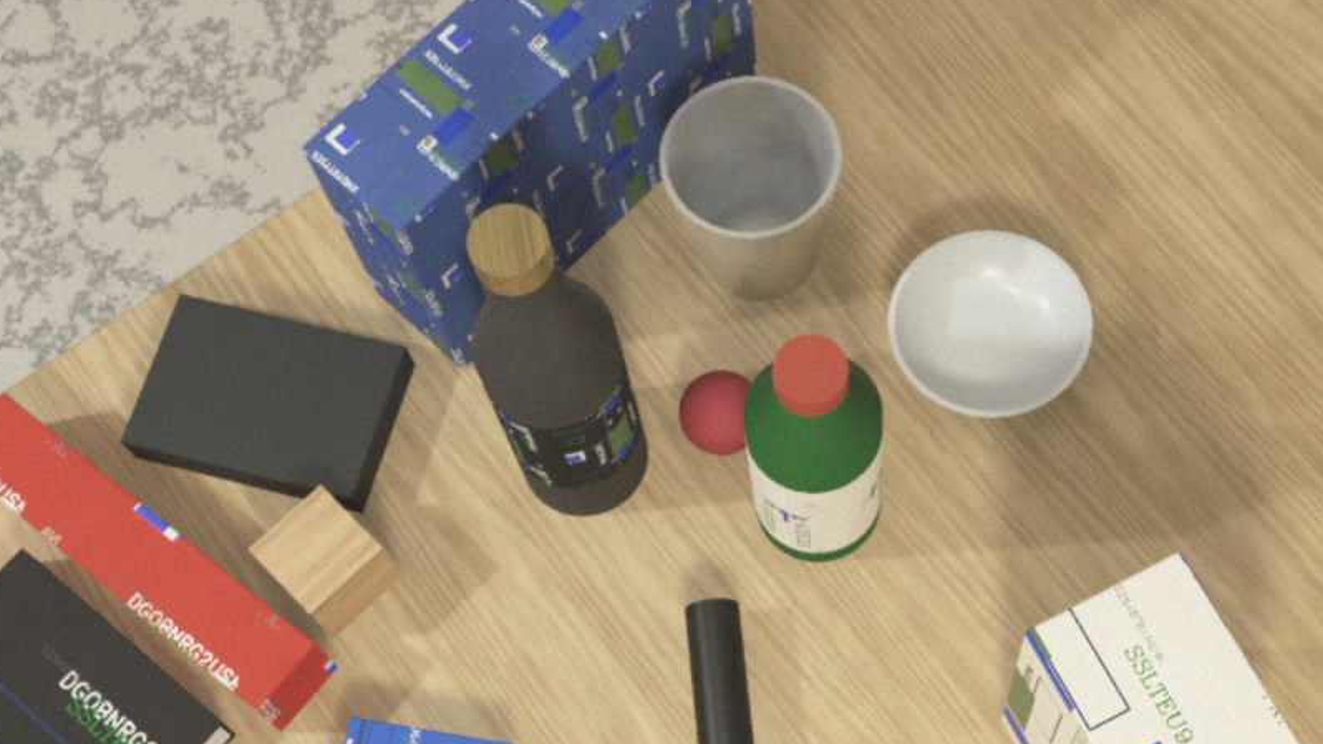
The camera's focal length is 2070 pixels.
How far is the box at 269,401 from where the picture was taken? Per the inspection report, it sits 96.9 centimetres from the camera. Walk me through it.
Depth: about 96.9 cm (from the question)
No estimate is needed, so the answer is 96.9 cm.
